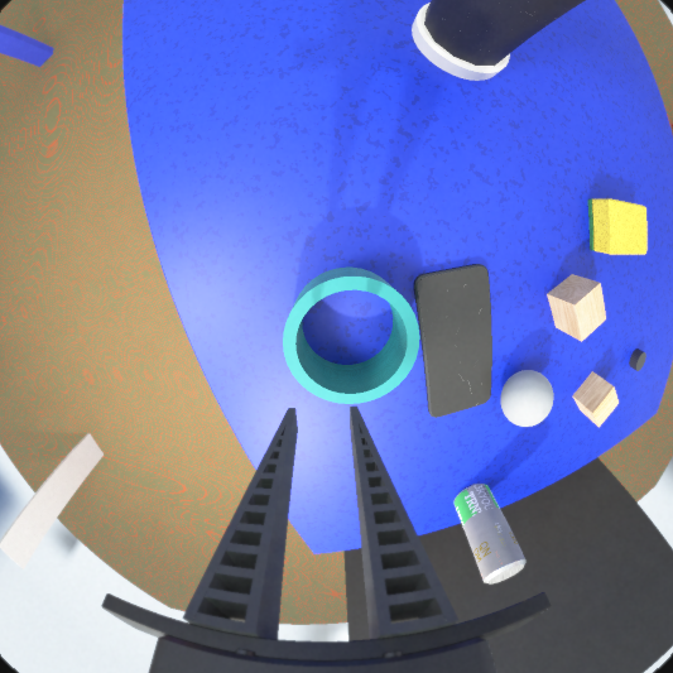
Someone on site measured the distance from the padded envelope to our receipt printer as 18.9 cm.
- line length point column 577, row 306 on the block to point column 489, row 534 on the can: 26 cm
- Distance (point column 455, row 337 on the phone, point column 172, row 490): 202.2 cm
